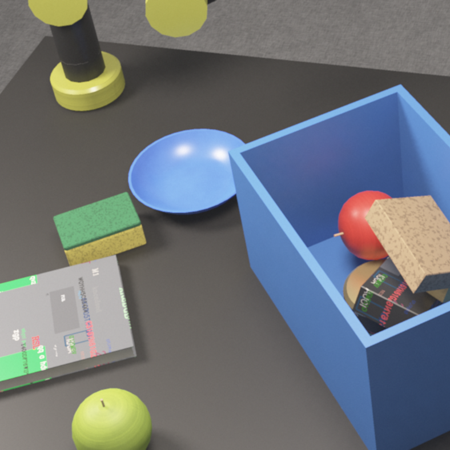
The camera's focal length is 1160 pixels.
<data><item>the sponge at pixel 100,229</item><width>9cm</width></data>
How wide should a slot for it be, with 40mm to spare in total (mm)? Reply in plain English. That would be 130mm.
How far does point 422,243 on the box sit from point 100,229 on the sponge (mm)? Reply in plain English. The distance from point 100,229 on the sponge to point 422,243 on the box is 401mm.
